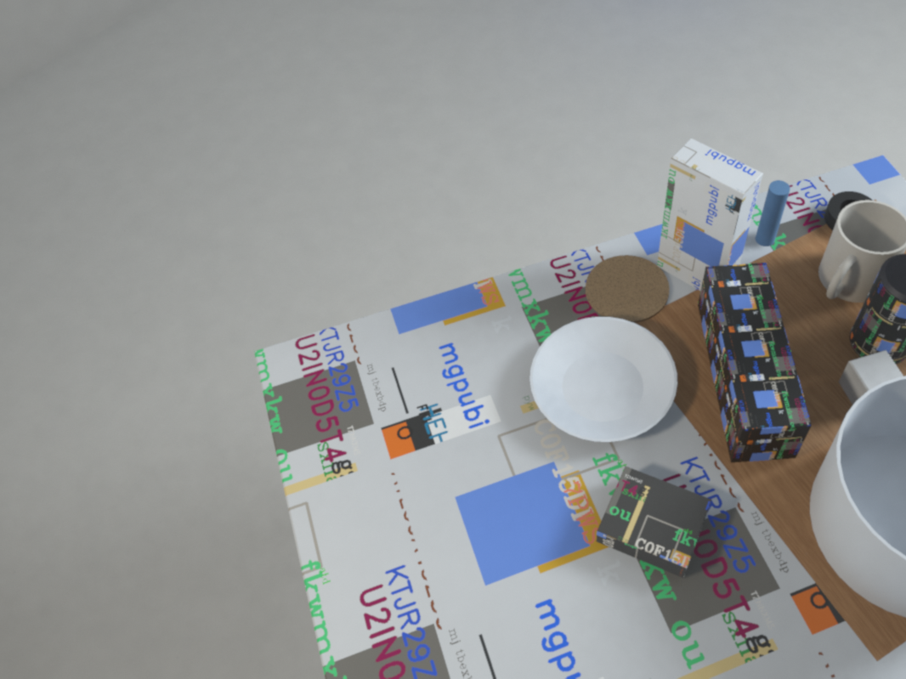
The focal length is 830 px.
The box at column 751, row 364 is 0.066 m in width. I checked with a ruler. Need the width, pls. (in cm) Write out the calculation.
Actual size = 6.6 cm, as given
There's nothing to calculate: the width is 6.6 cm.
